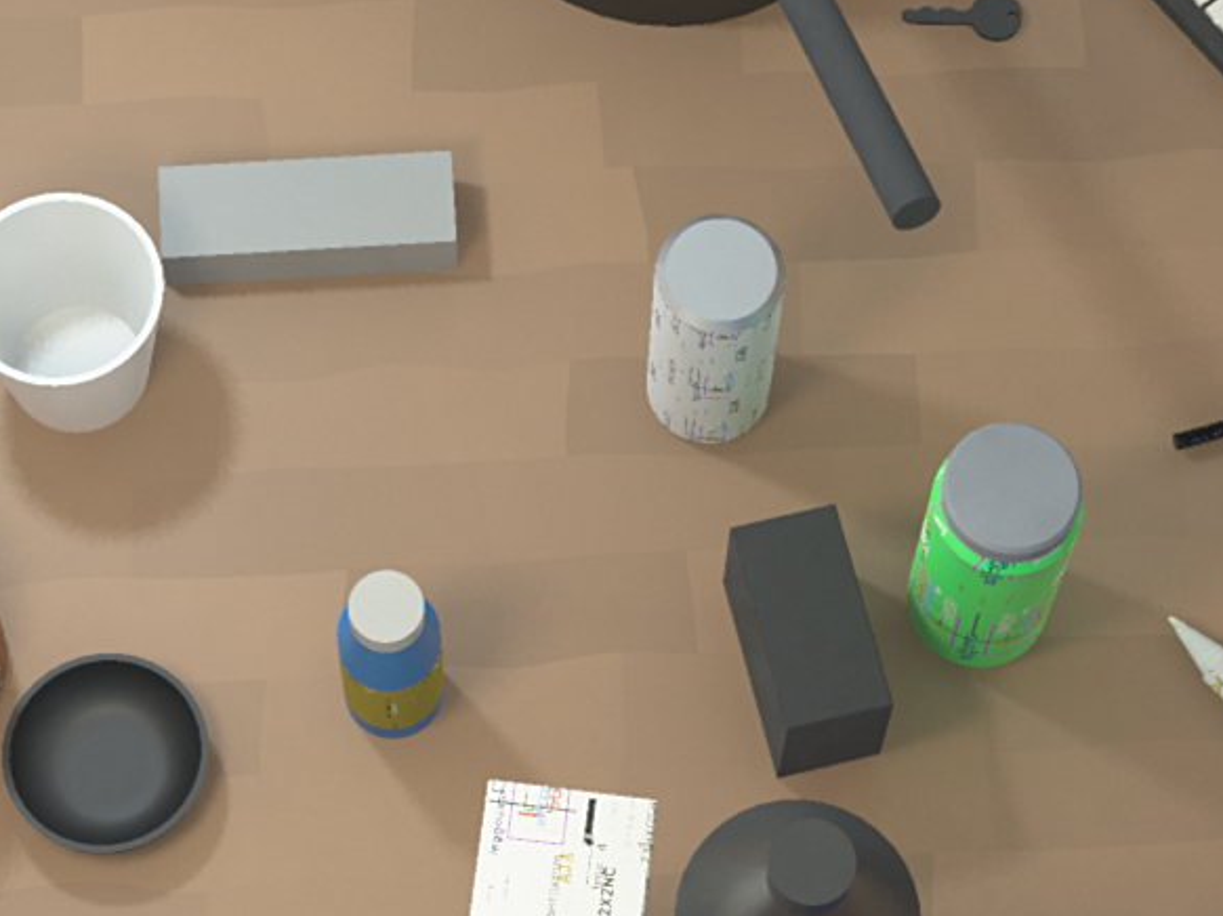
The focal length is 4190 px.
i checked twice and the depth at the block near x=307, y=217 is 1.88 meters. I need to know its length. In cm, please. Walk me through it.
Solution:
Distance from the camera: about 188.0 cm, as given
Edges: (159, 226), (453, 210)
Size in pixels = sqrt((453 - 159)^2 + (226 - 210)^2) = 294 px
Actual size = distance from the camera * size in pixels / focal length = 188.0 * 294 / 4190 = 13.2 cm
